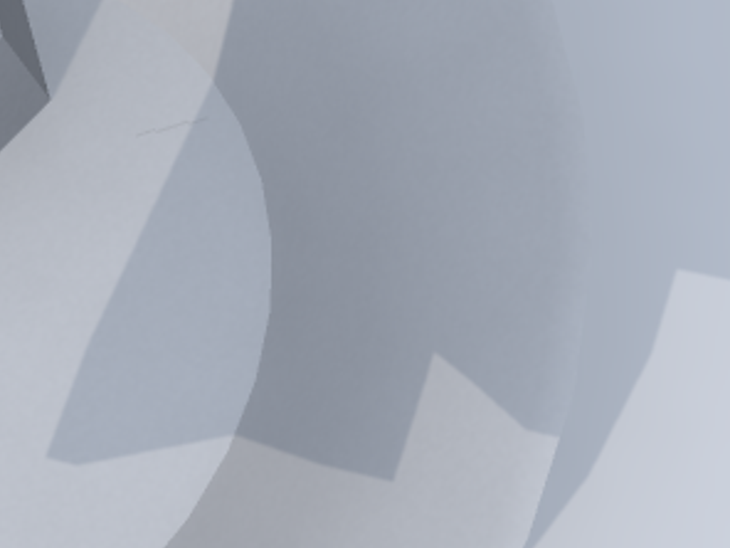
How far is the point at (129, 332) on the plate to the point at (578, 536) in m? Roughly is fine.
0.05 m
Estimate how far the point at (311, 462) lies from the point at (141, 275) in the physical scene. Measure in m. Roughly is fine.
0.03 m
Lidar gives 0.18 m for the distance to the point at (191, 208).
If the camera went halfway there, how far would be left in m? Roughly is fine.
0.09 m
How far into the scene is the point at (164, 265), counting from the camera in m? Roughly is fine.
0.18 m
